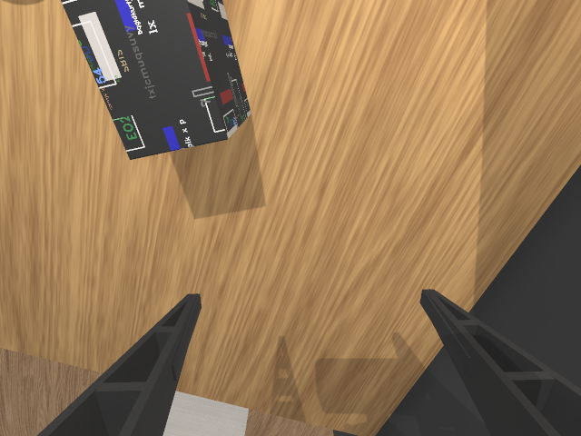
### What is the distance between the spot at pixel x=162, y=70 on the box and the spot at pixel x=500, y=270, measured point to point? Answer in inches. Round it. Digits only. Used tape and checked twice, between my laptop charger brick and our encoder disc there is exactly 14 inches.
14

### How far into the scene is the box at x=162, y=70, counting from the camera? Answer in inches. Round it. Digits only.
7

